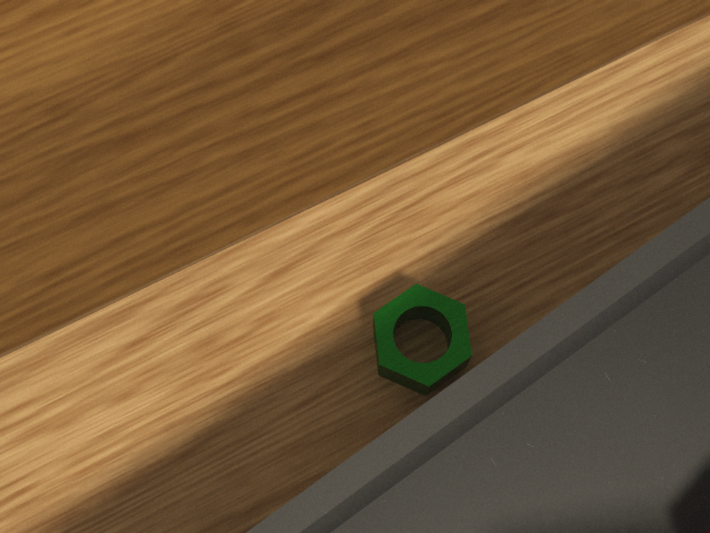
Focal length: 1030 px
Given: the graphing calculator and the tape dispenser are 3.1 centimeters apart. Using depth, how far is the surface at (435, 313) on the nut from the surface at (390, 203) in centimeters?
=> 5.1 centimeters
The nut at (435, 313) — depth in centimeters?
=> 36.5 centimeters
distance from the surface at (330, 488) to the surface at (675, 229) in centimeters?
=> 12.8 centimeters
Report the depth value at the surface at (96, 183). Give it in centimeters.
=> 124.5 centimeters
